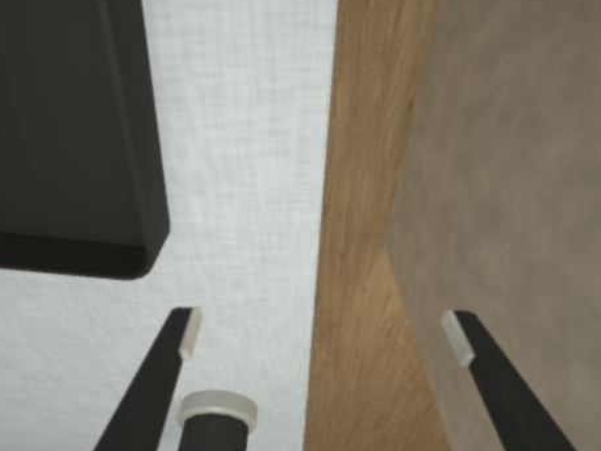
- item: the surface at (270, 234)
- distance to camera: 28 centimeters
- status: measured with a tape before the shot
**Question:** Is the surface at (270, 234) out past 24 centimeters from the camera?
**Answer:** yep

